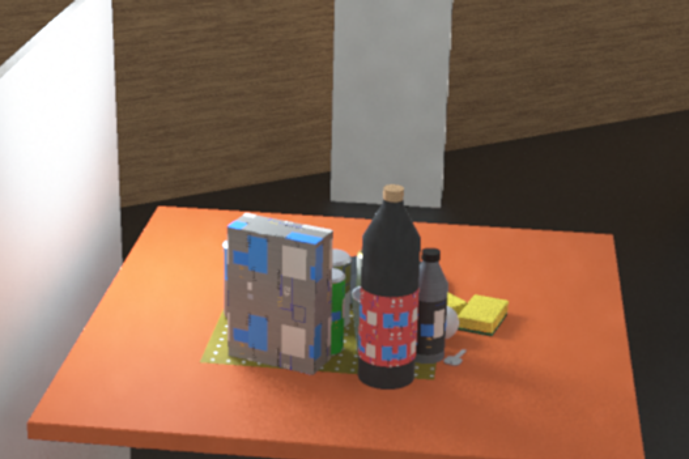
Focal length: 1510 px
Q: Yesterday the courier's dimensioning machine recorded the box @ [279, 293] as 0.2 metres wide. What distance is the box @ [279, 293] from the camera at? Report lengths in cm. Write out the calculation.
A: Actual span = 20.0 cm, as given
Edges: (227, 293), (331, 295)
Apparent span = √((331 - 227)² + (295 - 293)²) = 104 px
Distance = focal length × actual span / apparent span = 1510 × 20.0 / 104 = 290.4 cm
